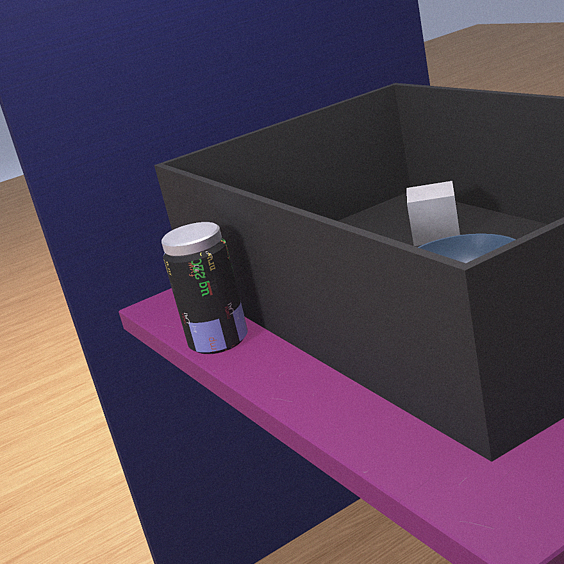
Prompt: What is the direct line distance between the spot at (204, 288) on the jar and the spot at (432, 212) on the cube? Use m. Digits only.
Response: 0.341

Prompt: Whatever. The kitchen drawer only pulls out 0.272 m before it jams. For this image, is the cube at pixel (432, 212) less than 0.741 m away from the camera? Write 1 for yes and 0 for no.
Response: 0

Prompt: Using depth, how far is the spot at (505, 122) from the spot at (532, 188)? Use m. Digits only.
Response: 0.091

